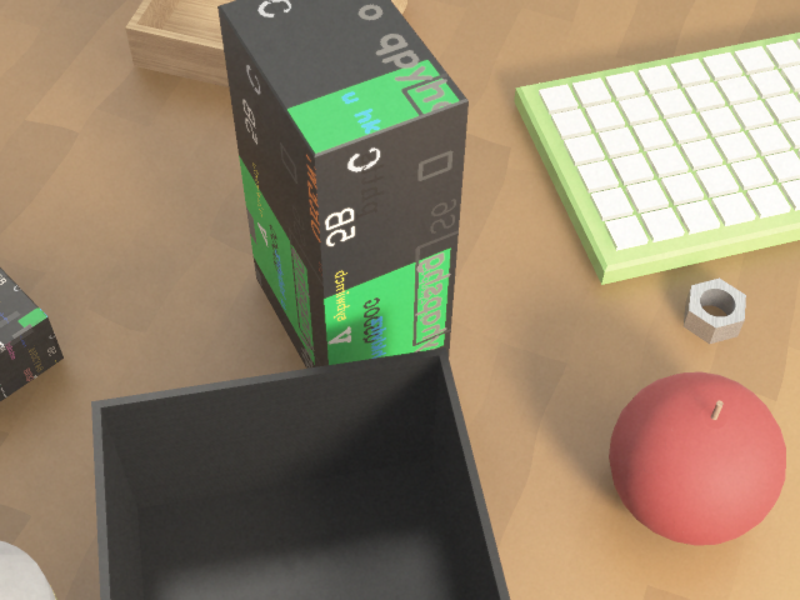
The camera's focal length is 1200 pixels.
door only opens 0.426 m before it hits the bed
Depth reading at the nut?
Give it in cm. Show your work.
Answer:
True span ≈ 2.7 cm
Endpoints: (686, 309), (744, 313)
Span in the image = √((744 - 686)² + (313 - 309)²) = 58 px
Depth = focal length · true span / span in the image = 1200 · 2.7 / 58 = 55.9 cm
